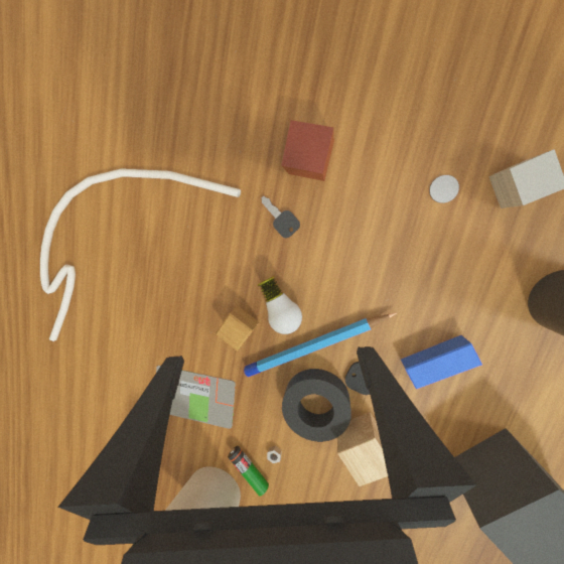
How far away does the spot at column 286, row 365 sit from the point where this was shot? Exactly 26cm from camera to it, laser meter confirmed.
The spot at column 286, row 365 sits 26cm from the camera.
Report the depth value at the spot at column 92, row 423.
The spot at column 92, row 423 sits 32cm from the camera.
